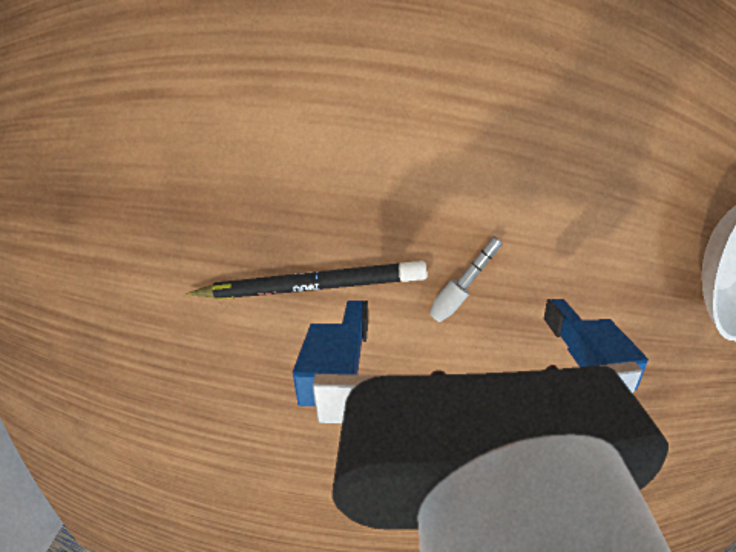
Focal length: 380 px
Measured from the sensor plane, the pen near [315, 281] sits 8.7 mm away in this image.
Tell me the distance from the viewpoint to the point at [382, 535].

275 mm

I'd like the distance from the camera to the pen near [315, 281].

Roughly 183 mm. The 8.7 mm figure must have the wrong number or unit.

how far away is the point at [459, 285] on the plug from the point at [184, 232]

145 mm

